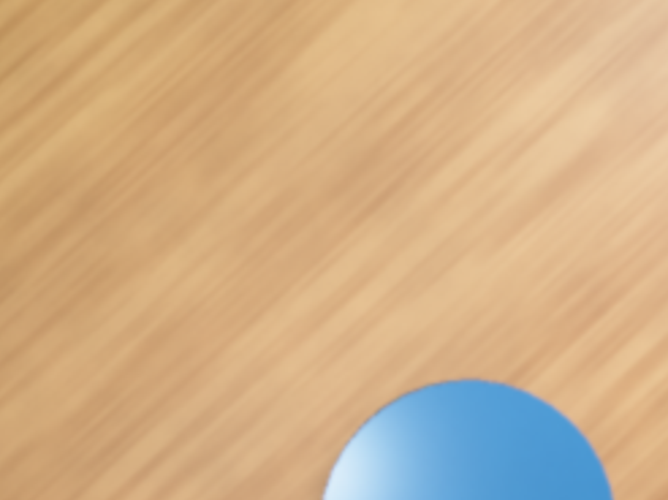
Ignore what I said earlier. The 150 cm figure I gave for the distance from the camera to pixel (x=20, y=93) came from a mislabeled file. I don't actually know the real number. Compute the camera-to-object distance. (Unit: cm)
31.4 cm.

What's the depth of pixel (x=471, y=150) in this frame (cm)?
31.4 cm.

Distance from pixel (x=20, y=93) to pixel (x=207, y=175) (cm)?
6.8 cm.

